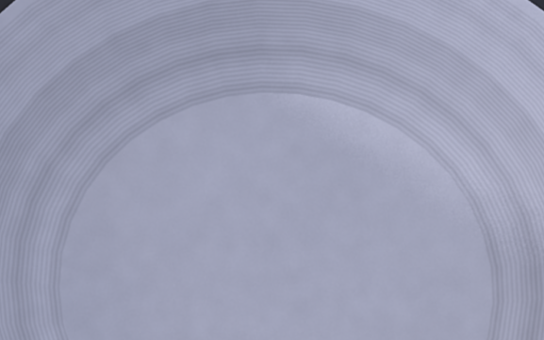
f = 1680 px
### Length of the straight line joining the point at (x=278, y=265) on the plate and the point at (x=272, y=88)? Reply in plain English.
I get 44 millimeters.

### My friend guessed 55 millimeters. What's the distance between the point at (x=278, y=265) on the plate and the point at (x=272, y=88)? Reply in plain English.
Somewhere around 44 millimeters.

